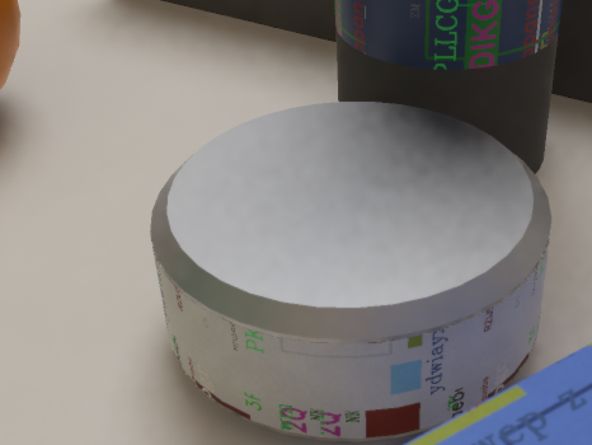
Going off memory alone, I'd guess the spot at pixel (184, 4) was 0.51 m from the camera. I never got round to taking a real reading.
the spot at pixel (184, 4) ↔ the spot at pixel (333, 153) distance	0.182 m.
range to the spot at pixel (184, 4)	0.374 m.
